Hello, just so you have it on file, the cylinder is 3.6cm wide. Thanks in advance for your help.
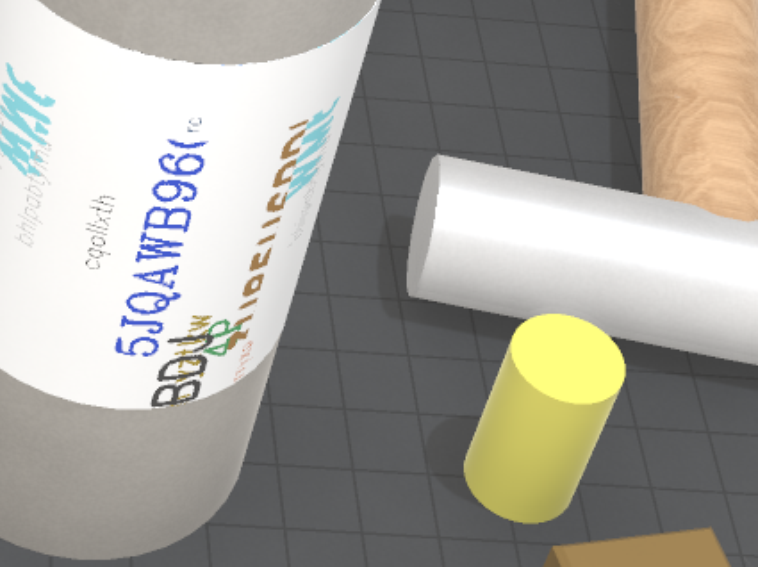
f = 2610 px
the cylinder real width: 3.6cm
